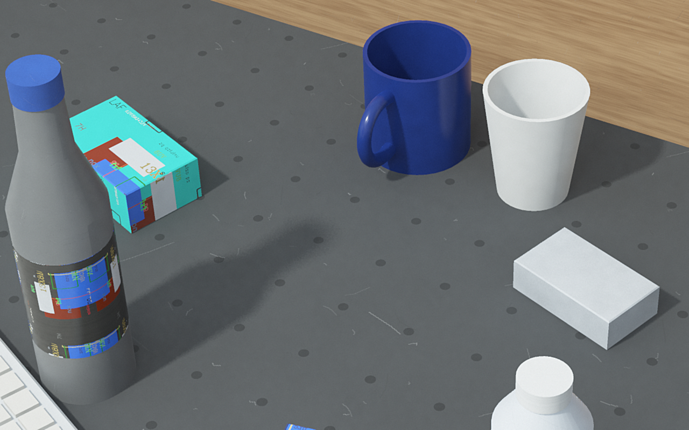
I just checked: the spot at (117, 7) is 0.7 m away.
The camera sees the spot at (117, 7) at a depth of 0.7 m.
